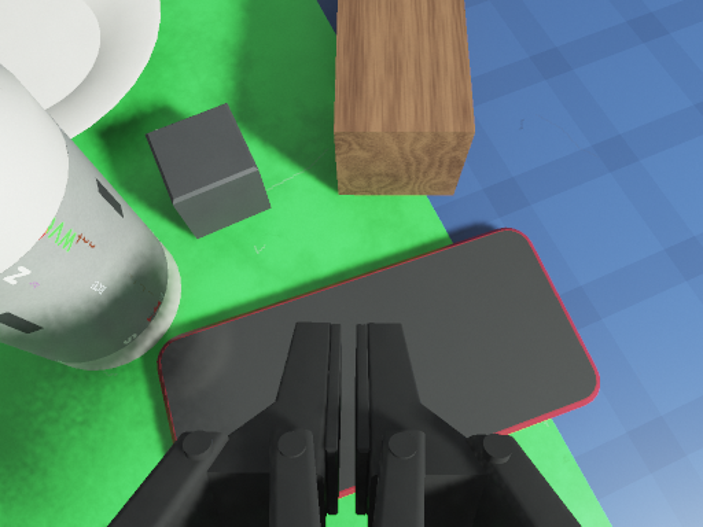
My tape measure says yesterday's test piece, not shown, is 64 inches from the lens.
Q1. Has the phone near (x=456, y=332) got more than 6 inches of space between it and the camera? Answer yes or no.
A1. yes

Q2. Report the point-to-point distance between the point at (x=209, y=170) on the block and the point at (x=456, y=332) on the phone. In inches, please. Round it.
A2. 4 inches

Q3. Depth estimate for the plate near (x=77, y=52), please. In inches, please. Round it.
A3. 9 inches

